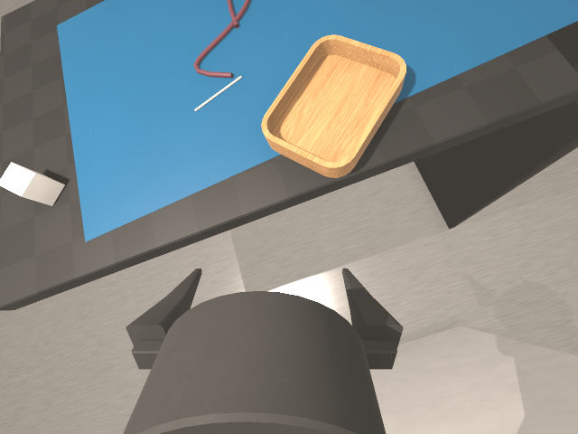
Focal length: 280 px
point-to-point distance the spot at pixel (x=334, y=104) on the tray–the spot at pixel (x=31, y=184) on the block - 40.1 cm
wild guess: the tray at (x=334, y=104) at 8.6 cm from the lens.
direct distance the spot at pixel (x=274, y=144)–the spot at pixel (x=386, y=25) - 22.1 cm
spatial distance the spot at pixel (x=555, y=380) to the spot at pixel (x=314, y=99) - 53.8 cm
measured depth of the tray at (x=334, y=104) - 34.8 cm
